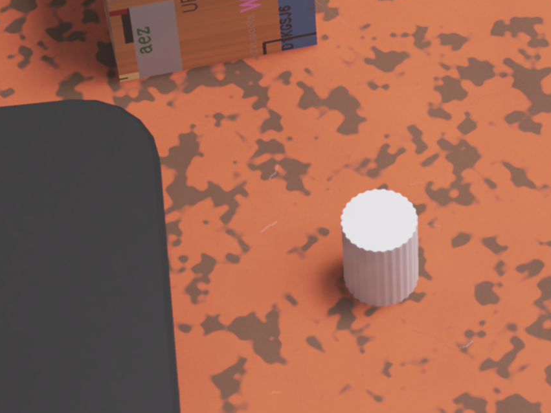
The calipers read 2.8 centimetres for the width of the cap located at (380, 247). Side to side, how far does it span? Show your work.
Real size = 2.8 cm (from the question)
There's nothing to calculate: the width is 2.8 cm.
